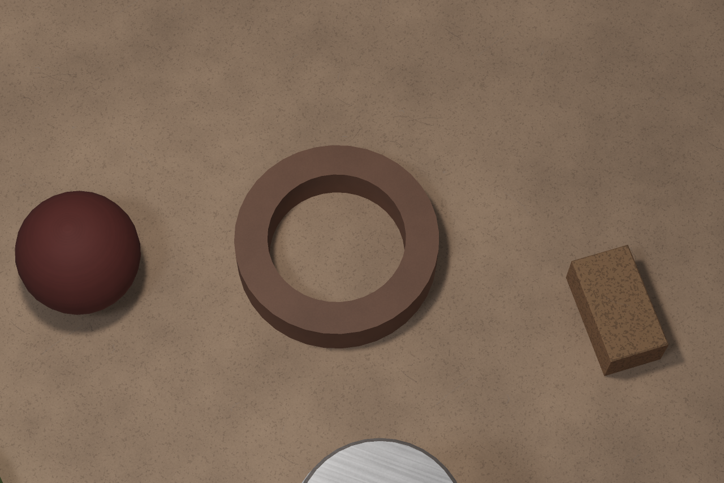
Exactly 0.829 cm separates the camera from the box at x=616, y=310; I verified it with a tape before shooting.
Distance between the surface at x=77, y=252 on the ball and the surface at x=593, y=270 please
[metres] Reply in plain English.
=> It's about 0.276 meters.
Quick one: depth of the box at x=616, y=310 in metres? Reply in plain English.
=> I think there's been a mix-up: it looks like 0.829 meters, not 0.829 cm.
